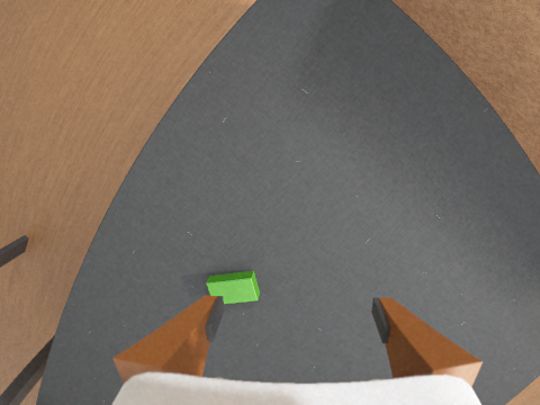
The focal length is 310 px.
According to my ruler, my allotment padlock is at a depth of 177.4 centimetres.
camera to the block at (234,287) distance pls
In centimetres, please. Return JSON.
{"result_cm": 33.2}
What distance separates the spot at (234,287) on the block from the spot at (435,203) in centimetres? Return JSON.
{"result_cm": 23.7}
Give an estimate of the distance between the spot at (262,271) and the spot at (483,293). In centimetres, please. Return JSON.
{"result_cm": 28.4}
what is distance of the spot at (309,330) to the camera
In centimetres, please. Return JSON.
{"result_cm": 36.1}
